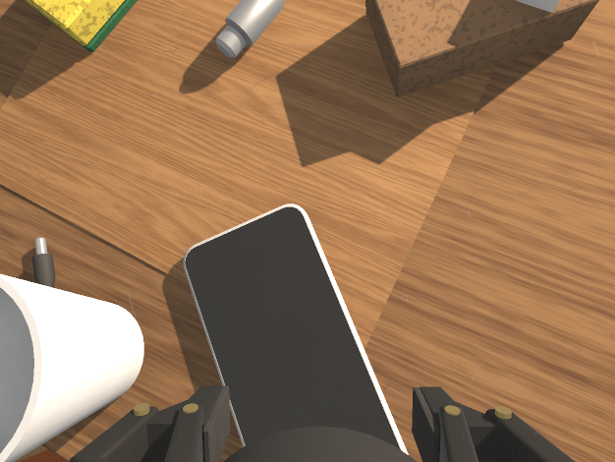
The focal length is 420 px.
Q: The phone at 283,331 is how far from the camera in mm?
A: Close to 209 mm.
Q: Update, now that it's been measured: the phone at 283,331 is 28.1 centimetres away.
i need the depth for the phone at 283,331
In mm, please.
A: It's 281 mm away.
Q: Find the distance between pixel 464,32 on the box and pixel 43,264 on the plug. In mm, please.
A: 343 mm
